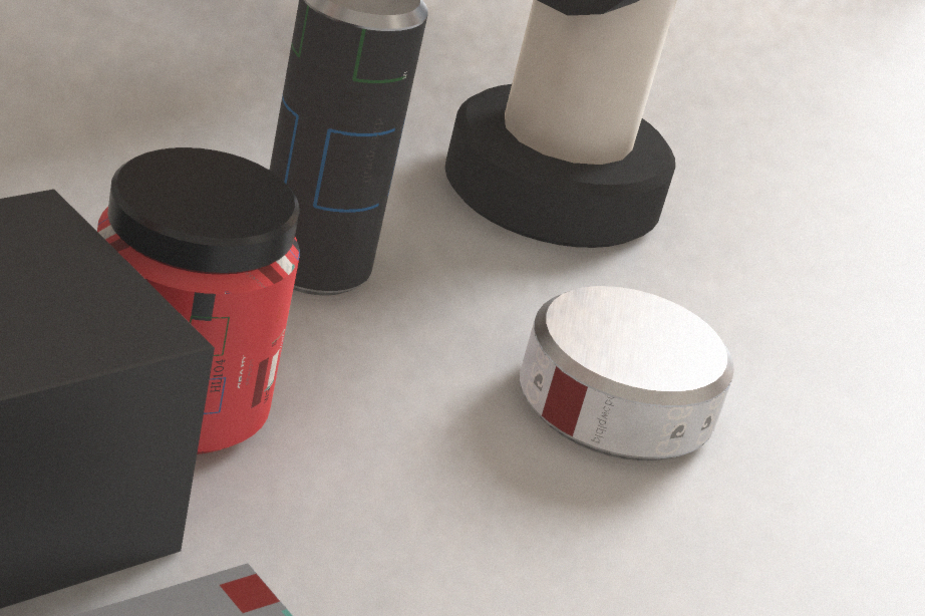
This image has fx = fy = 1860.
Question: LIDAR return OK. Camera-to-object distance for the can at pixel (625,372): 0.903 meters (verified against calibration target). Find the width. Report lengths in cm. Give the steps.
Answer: Distance ≈ 90.3 cm (as stated)
Edges: (528, 341), (722, 405)
Span in the image = √((722 − 528)² + (405 − 341)²) = 204 px
Real span = distance × span in the image ÷ focal length = 90.3 × 204 ÷ 1860 = 9.9 cm
